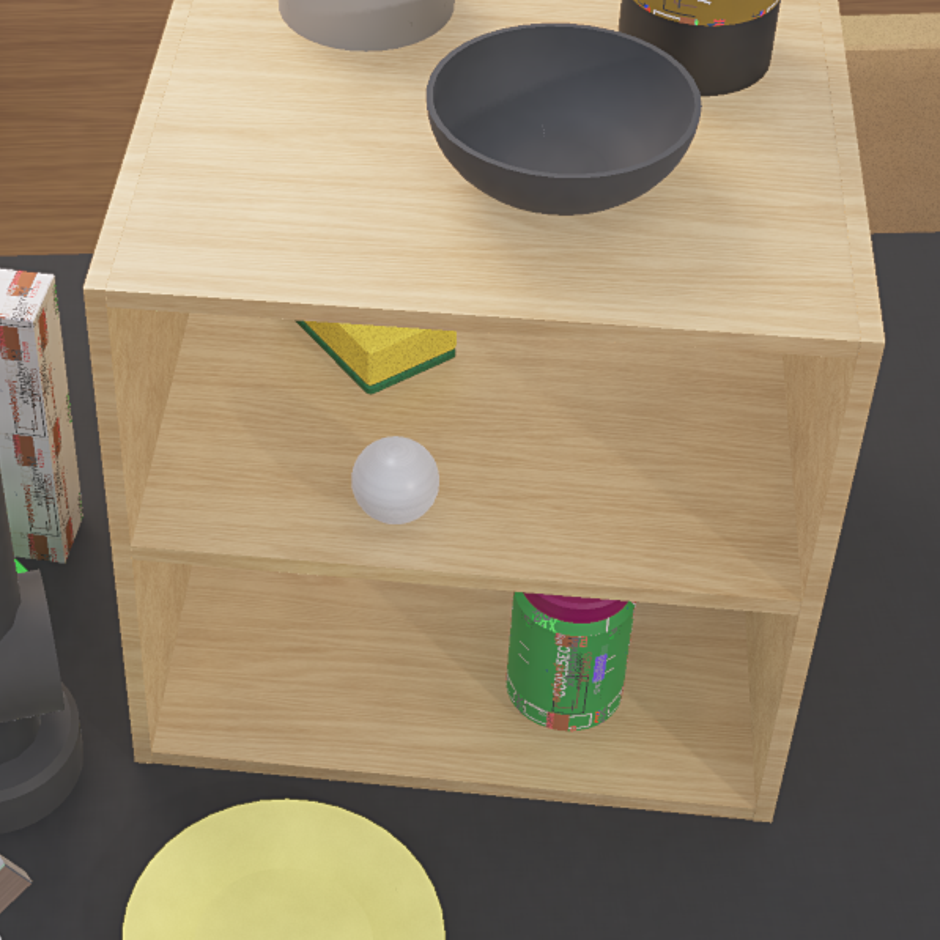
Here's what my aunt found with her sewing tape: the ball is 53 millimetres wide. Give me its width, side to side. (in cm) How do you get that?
Actual size ≈ 5.3 cm (from the question)
So the width is 5.3 cm.
